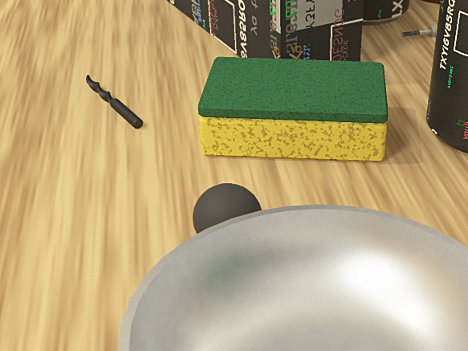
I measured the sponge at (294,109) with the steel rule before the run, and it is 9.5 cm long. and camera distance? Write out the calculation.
True span = 9.5 cm, as given
Endpoints: (197, 105), (388, 112)
Span in the image = sqrt((388 - 197)^2 + (112 - 105)^2) = 191 px
Focal length ≈ 720 px
Distance = focal length * true span / span in the image = 720 * 9.5 / 191 = 35.8 cm
